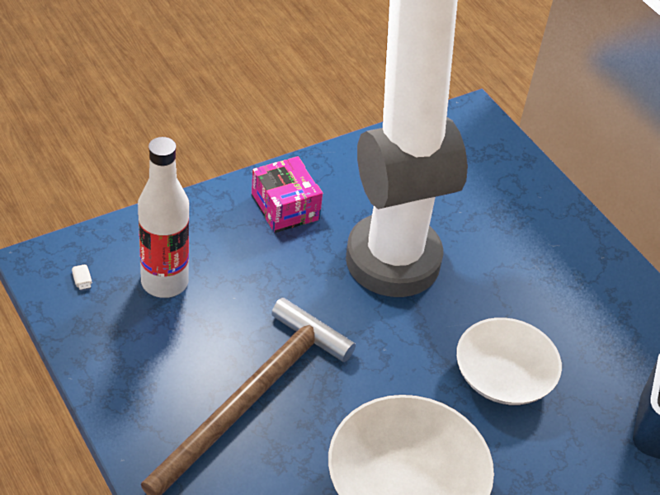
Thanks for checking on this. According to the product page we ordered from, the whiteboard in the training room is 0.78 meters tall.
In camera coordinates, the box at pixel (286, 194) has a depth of 1.6 meters.
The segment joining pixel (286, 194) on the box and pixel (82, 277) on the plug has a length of 0.28 meters.
